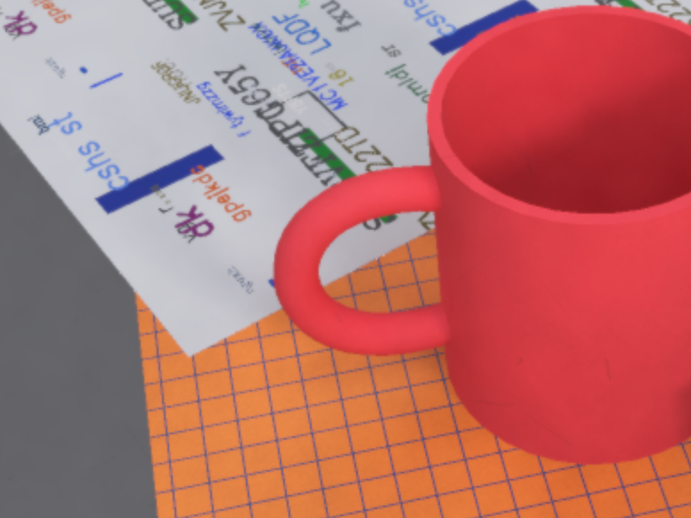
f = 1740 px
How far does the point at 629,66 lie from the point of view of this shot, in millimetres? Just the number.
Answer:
395
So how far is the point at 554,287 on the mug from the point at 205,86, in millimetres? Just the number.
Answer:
175
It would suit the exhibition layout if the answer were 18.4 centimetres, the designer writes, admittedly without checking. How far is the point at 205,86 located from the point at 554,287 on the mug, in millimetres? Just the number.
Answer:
175
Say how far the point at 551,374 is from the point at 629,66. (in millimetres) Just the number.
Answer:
75
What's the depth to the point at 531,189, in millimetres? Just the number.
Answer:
422
